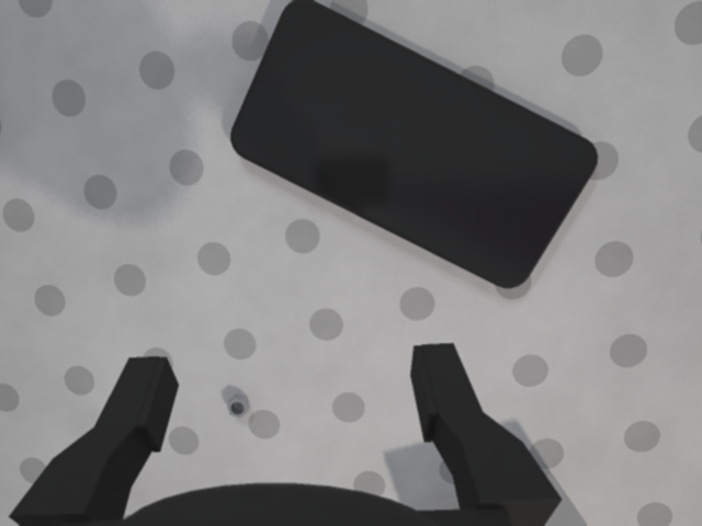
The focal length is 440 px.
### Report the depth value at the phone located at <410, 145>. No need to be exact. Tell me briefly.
The phone located at <410, 145> sits 19 cm from the camera.

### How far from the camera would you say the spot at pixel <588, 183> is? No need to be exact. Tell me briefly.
The depth of the spot at pixel <588, 183> is 20 cm.

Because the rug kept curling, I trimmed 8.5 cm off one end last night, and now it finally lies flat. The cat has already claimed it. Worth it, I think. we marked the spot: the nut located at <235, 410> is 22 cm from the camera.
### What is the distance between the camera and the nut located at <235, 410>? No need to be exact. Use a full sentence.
Measured from the camera, the nut located at <235, 410> is 22 cm away.

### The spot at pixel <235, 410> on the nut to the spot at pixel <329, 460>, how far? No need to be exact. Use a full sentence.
The Euclidean distance from the spot at pixel <235, 410> on the nut to the spot at pixel <329, 460> measures 6 cm.

